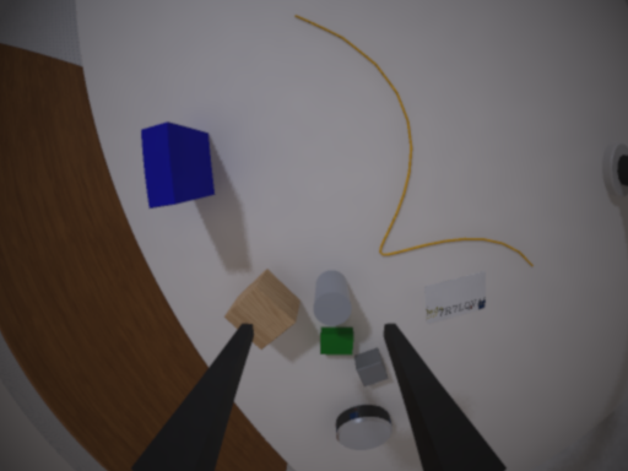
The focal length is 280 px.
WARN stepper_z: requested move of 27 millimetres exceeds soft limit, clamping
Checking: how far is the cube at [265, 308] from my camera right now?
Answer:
273 millimetres.
